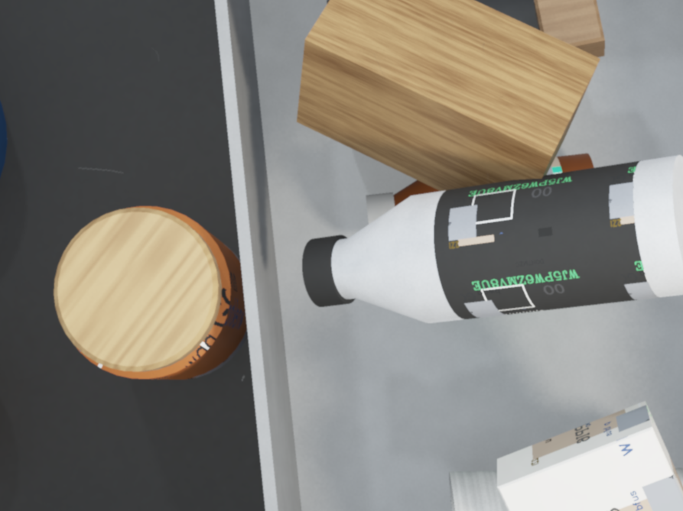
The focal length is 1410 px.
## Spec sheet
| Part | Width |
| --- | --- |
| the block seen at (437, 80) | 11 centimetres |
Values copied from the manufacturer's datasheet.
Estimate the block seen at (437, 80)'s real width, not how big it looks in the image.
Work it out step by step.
Real size ≈ 11.0 cm, as given
There's nothing to calculate: the width is 11.0 cm.
